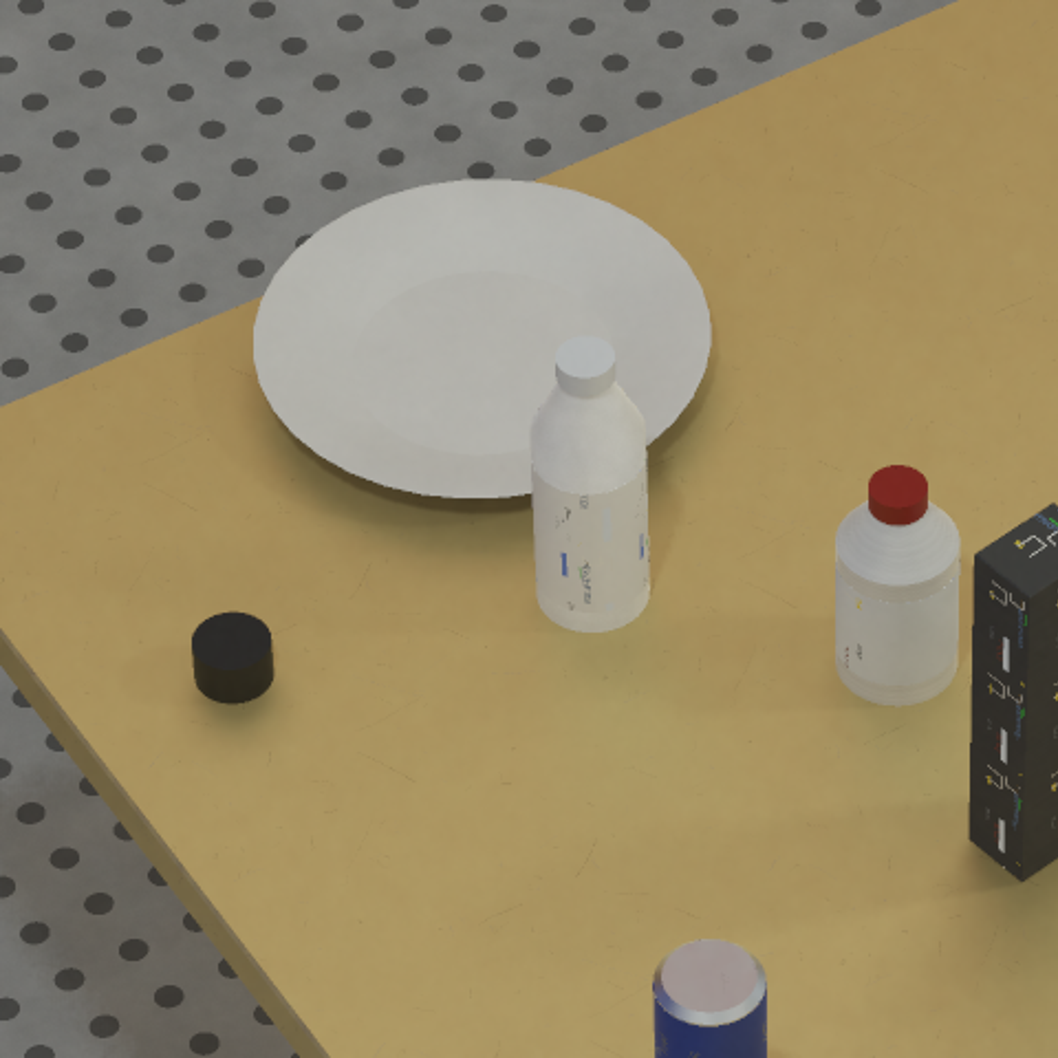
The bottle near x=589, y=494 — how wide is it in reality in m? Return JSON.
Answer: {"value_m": 0.06}
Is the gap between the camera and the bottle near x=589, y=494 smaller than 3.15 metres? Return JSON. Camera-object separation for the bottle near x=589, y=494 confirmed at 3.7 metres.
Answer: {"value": false}
